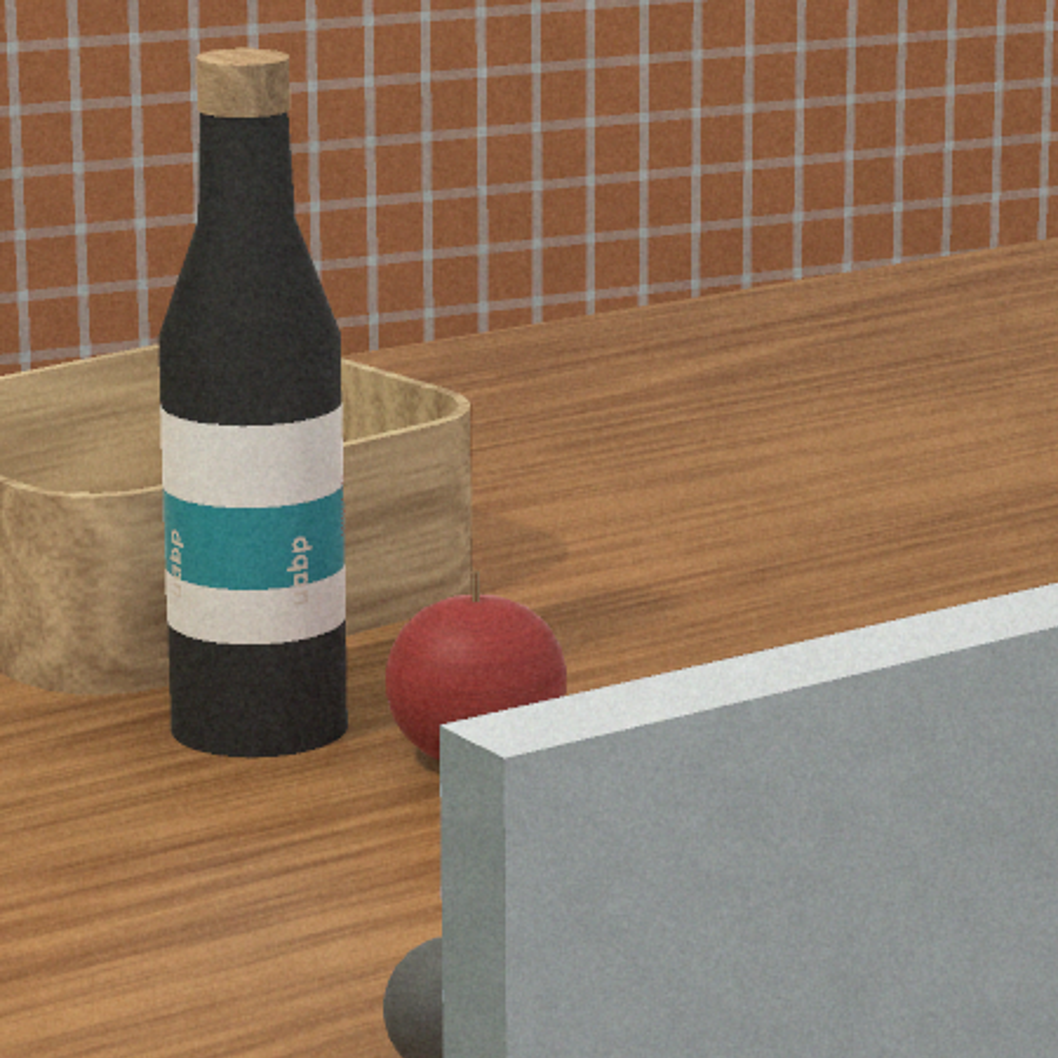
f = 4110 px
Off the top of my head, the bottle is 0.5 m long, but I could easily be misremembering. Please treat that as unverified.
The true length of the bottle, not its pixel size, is 0.2 m.
